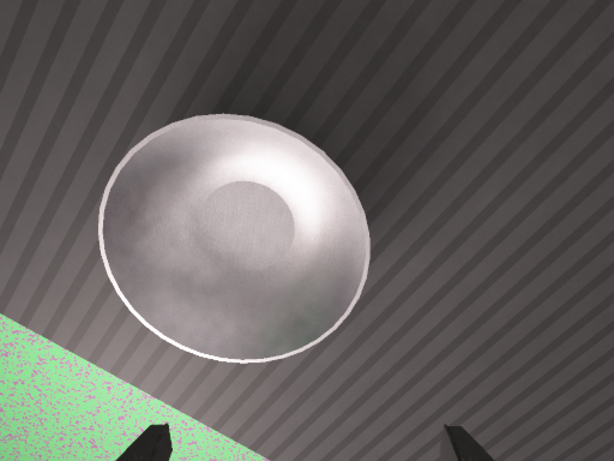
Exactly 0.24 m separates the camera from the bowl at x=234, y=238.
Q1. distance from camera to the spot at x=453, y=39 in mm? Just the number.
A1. 198

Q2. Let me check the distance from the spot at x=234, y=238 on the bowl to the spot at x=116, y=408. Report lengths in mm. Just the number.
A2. 950

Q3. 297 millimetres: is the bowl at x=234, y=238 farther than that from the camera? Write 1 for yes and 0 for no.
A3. 0

